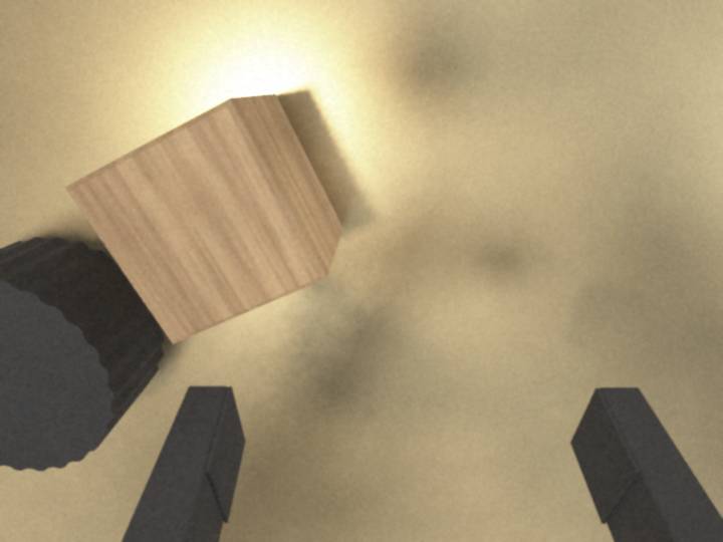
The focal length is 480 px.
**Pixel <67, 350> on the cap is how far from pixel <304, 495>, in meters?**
roughly 0.09 m

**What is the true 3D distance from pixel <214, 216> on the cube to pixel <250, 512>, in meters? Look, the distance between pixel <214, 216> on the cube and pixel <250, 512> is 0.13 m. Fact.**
From what you told me, 0.13 m.

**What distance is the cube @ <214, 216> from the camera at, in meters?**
0.09 m.

